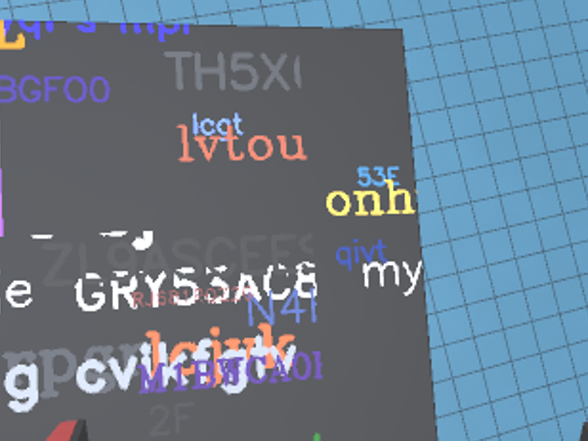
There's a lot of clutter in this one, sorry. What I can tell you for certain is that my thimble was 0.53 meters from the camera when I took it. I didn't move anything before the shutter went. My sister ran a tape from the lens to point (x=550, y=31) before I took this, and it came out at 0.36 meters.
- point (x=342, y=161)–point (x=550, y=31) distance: 0.178 meters
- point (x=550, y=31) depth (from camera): 0.36 meters
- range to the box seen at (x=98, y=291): 0.208 meters
